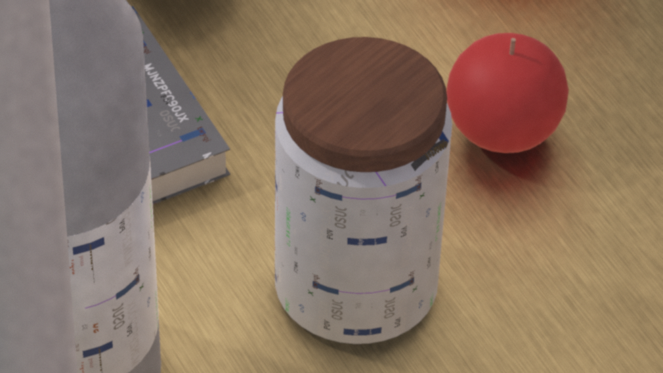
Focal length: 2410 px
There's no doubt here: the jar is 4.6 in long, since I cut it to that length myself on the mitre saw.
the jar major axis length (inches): 4.6
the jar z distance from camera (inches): 32.5
